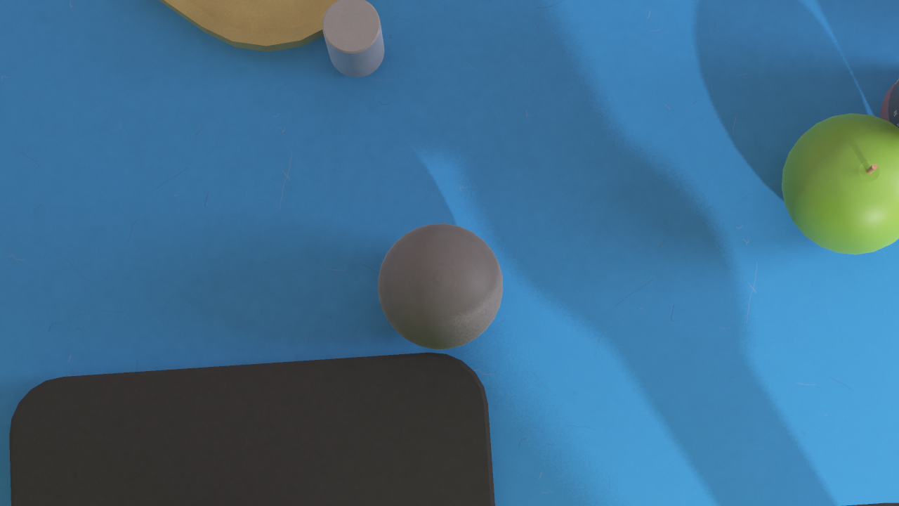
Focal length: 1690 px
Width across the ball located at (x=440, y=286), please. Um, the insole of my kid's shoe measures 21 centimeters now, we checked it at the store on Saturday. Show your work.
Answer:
Distance ≈ 74.9 cm
Opposite edges: (378, 286), (502, 286)
Size in pixels = 502 - 378 = 124 px
Physical size = distance * size in pixels / focal length = 74.9 * 124 / 1690 = 5.5 cm
